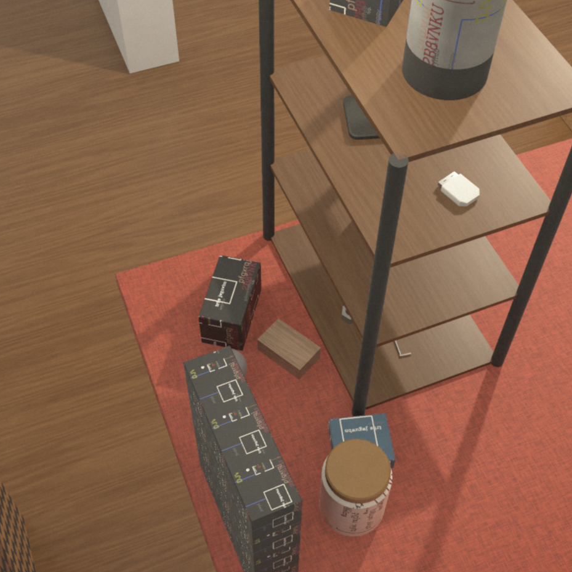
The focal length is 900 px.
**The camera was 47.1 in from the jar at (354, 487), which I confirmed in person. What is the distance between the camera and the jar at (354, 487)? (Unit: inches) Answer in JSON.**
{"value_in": 47.1}

